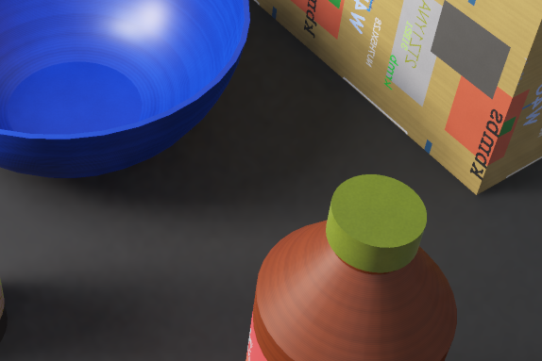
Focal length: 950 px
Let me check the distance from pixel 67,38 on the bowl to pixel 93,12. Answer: They're about 2.3 centimetres apart.
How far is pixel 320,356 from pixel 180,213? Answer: Estimated: 19.8 centimetres.
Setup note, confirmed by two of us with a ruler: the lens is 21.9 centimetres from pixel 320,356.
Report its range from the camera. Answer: Using the given value, 21.9 centimetres.
